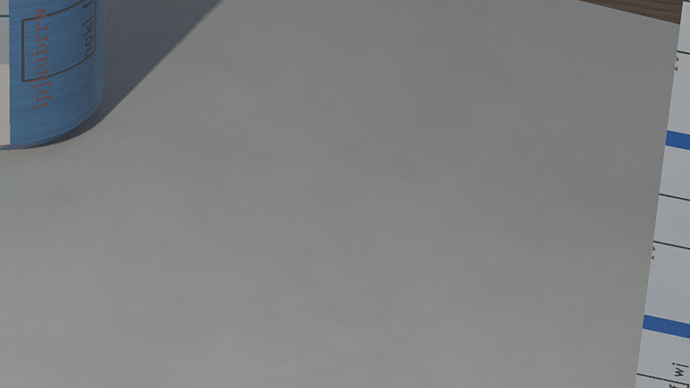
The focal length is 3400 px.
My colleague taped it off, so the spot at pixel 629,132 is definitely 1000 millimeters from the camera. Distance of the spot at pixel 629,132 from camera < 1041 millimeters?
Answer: Yes
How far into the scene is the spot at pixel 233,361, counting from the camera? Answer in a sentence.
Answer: The spot at pixel 233,361 has a depth from the camera of 899 millimeters.
